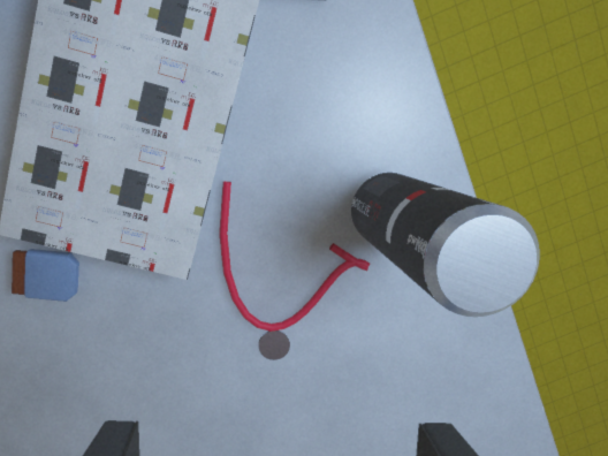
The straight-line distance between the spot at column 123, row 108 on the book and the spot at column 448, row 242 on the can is 8 inches.
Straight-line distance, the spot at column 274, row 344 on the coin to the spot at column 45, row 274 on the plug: 6.9 inches.
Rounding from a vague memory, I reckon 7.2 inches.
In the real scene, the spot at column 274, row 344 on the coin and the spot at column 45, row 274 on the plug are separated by 6.9 inches, point to point.
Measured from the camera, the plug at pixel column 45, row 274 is 11.9 inches away.
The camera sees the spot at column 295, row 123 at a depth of 12.5 inches.
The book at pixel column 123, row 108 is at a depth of 10.7 inches.
